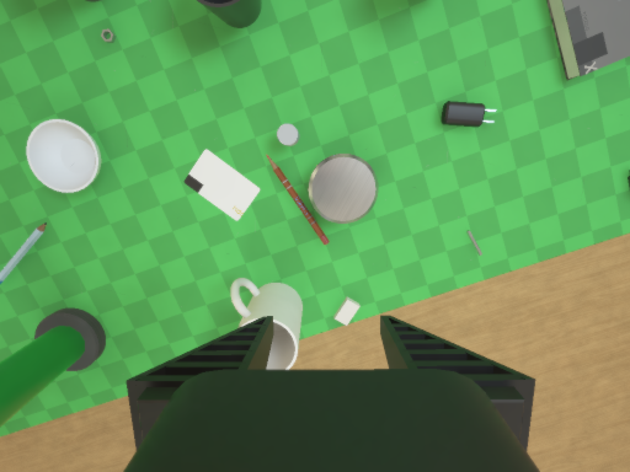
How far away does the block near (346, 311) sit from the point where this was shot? 490 mm
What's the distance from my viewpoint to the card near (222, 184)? 464 mm
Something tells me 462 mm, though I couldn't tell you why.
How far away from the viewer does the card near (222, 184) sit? 464 mm
